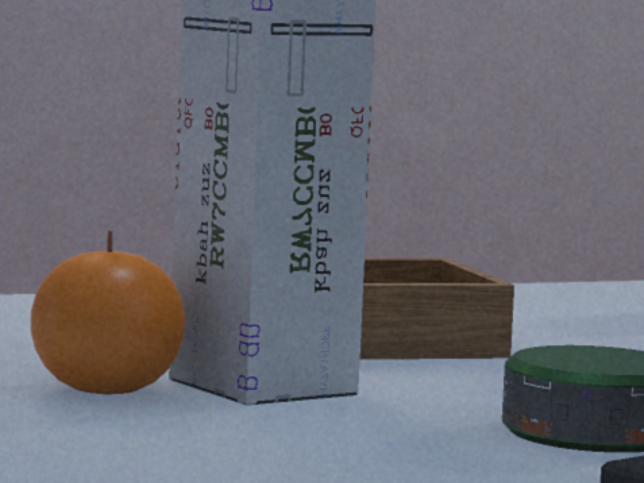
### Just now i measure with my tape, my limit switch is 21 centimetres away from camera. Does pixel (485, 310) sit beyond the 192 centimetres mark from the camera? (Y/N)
N

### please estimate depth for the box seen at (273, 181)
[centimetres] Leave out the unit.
110.1

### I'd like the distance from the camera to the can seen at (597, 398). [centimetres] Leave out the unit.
103.4

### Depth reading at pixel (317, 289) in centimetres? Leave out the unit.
112.5

